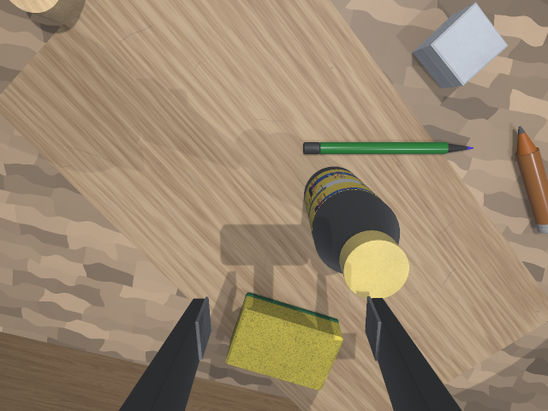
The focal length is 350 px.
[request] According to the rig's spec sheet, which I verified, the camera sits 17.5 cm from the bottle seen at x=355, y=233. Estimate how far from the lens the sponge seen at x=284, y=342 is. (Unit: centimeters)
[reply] 30.5 cm
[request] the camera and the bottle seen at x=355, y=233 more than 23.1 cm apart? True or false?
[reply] false
